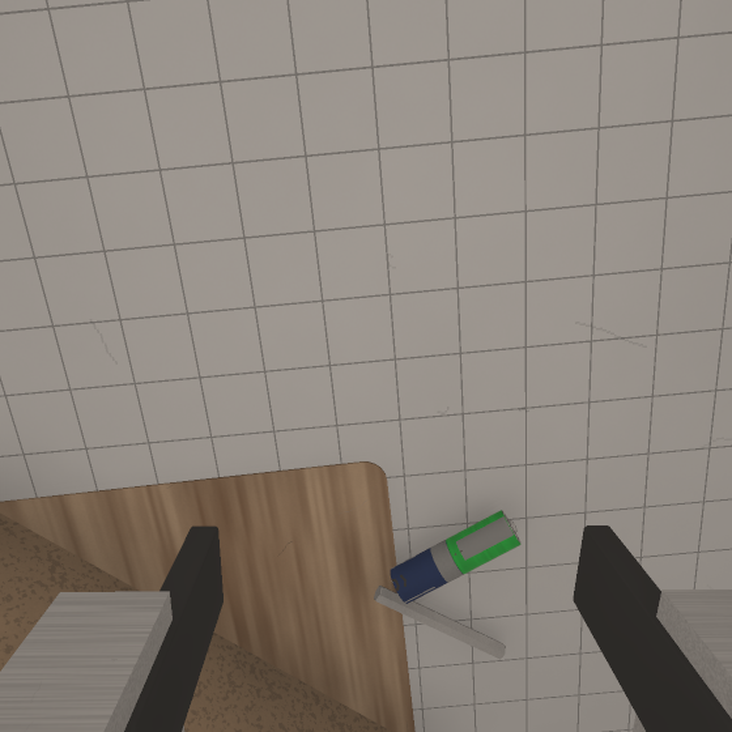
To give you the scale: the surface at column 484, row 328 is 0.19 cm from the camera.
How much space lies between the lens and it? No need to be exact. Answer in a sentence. About 0.19 m, going by the photo. Is 0.19 cm a typo?
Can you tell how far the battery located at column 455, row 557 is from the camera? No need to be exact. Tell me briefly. Roughly 0.2 m from the viewpoint.
